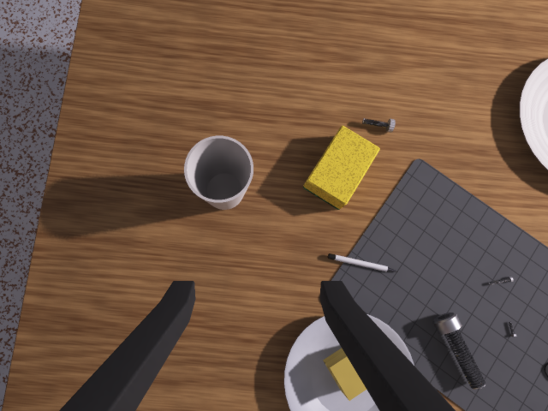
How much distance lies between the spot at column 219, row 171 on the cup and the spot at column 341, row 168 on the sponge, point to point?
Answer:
My estimate is 16.5 centimetres.
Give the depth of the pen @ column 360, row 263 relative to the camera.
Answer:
Estimated at 53 centimetres.
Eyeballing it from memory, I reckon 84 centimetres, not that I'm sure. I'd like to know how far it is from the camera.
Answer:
The camera is 53 centimetres from the pen @ column 360, row 263.
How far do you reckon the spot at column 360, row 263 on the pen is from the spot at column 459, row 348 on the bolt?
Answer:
Straight line: 15.9 centimetres.
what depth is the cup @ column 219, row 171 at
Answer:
Roughly 53.7 centimetres.
